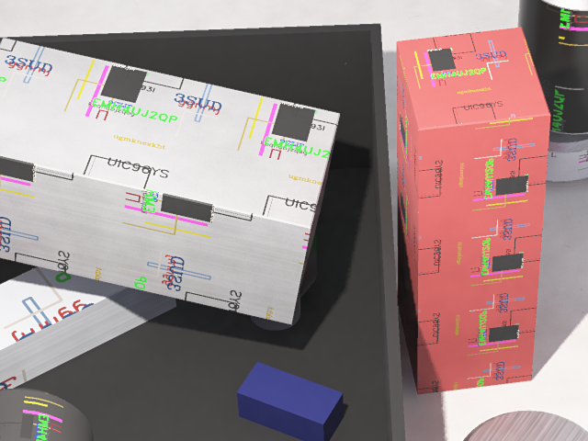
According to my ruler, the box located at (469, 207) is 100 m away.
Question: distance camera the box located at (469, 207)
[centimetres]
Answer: It looks closer to 101.8 centimeters, so I'd double-check that 100 m.

